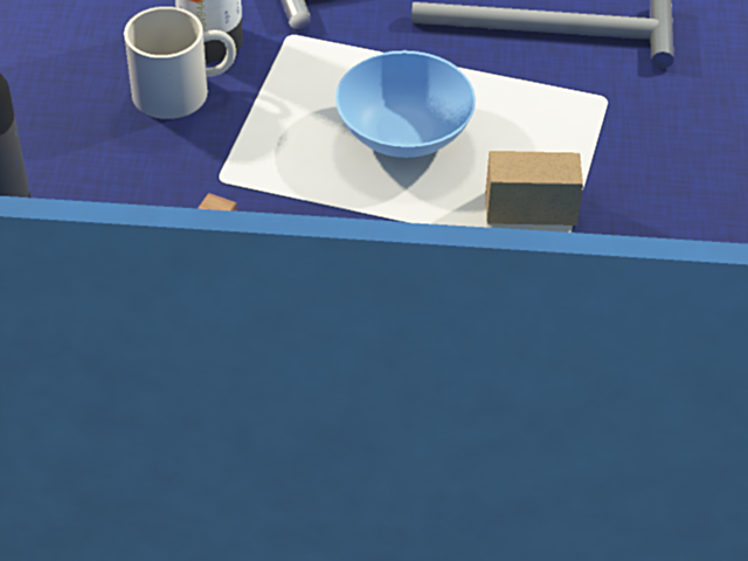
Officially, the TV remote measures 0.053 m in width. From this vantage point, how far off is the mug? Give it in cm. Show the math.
Actual size ≈ 10.5 cm
Endpoints: (126, 38), (206, 85)
Apparent size = sqrt((206 - 126)^2 + (85 - 38)^2) = 93 px
Focal length ≈ 1700 px
Depth = focal length * actual size / apparent size = 1700 * 10.5 / 93 = 191.9 cm
